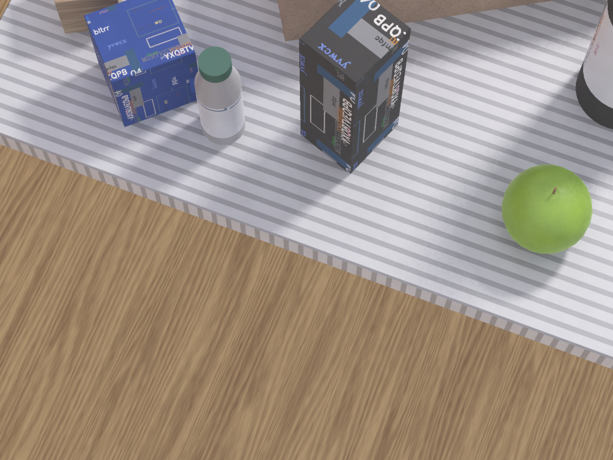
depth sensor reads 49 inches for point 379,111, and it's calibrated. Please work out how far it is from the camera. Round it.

From what you told me, 49 inches.

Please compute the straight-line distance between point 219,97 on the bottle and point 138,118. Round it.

Straight line: 5 inches.

